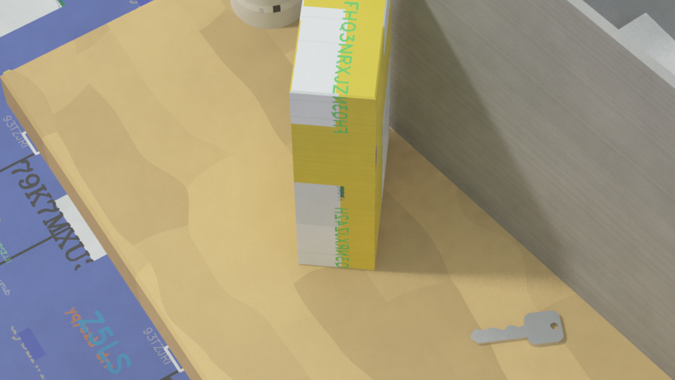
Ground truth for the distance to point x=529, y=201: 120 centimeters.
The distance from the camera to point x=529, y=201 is 120 centimeters.
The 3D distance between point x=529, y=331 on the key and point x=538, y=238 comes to 5.5 centimeters.
